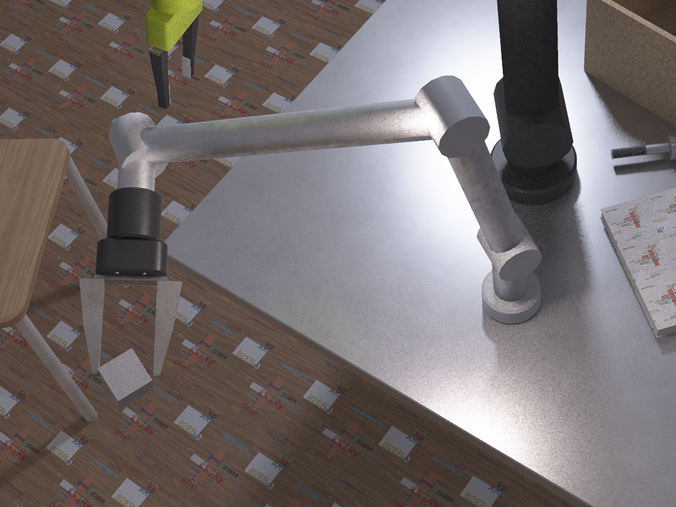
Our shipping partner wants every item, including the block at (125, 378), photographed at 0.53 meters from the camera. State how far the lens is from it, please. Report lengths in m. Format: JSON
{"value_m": 1.39}

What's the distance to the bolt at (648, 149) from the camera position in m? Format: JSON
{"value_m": 1.71}

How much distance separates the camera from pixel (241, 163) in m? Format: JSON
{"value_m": 1.85}

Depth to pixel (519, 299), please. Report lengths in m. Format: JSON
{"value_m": 1.59}

